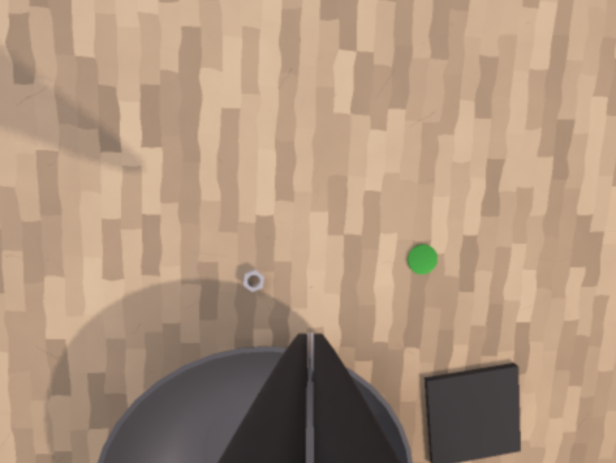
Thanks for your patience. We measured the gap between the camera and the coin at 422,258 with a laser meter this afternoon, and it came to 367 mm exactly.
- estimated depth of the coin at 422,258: 367 mm
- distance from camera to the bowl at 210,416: 366 mm
